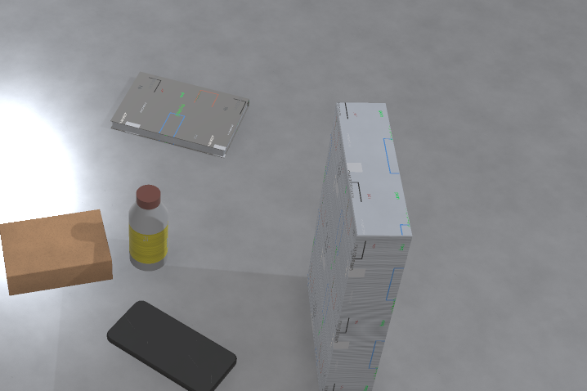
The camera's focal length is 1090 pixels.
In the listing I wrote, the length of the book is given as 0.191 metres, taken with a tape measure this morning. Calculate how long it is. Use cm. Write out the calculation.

Actual span: about 19.1 cm (your figure)
So the length is 19.1 cm.
